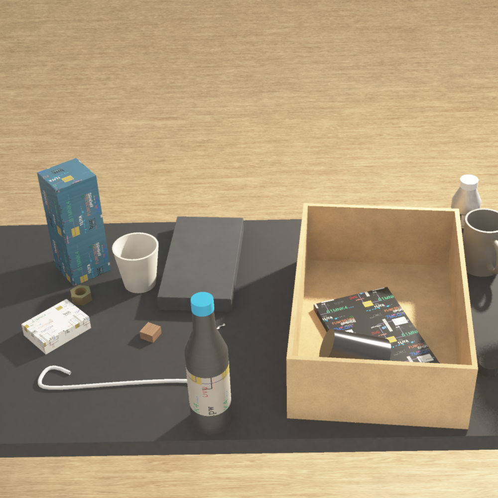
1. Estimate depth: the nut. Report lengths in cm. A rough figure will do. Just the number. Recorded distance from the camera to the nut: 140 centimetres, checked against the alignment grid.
140
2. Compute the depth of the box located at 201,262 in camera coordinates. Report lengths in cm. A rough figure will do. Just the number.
141
